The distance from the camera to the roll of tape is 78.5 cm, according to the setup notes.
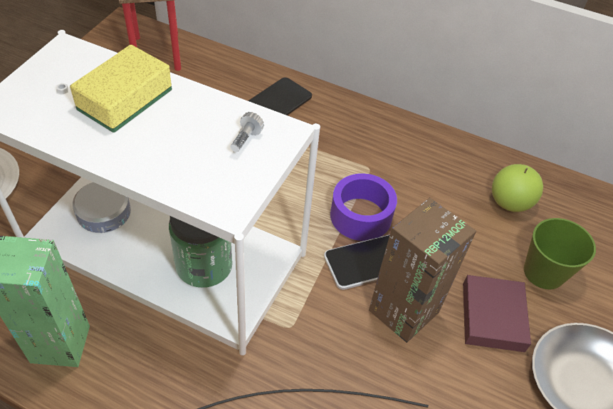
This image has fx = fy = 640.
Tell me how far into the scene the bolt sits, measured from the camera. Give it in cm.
~55.9 cm

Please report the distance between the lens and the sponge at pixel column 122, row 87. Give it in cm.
~56.5 cm

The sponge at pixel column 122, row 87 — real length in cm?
~8.3 cm

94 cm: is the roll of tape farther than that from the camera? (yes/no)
no

